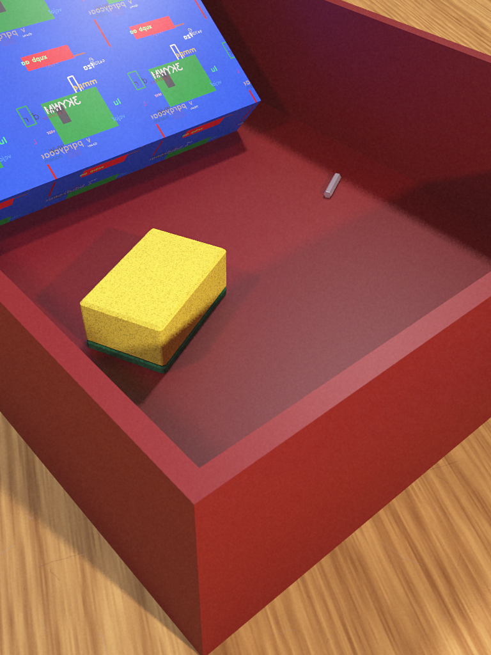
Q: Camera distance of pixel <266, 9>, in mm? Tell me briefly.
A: 676 mm.
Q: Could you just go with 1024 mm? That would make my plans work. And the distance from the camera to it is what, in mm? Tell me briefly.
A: 676 mm, roughly.
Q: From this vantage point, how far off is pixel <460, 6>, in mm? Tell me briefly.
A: 956 mm, roughly.
